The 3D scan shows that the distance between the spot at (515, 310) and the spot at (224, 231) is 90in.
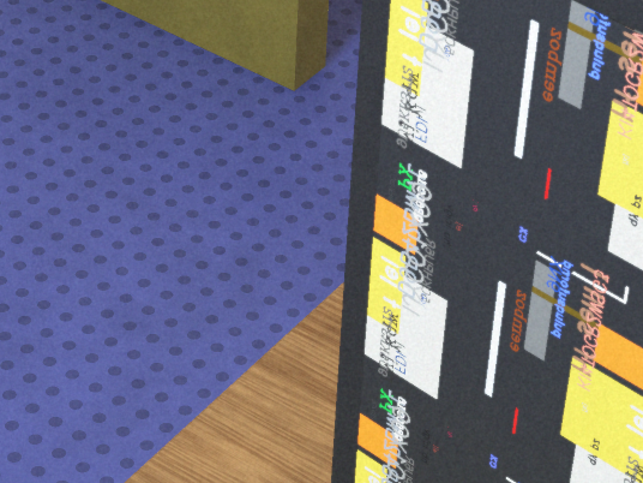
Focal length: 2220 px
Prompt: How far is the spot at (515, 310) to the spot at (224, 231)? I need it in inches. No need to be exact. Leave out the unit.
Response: 90

